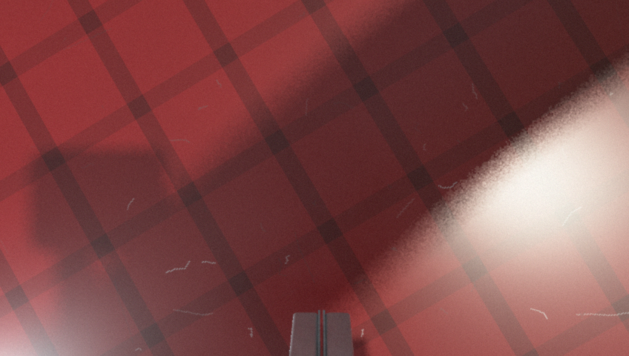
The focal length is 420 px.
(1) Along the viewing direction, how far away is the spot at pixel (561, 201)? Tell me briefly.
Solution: I'd estimate 175 mm.
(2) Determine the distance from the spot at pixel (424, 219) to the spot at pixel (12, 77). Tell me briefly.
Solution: Roughly 192 mm.
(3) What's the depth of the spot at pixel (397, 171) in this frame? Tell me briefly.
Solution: Roughly 178 mm from the viewpoint.
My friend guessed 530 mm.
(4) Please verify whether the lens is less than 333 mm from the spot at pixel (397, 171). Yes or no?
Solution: yes
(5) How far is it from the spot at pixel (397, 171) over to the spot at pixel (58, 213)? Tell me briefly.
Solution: I get 149 mm.
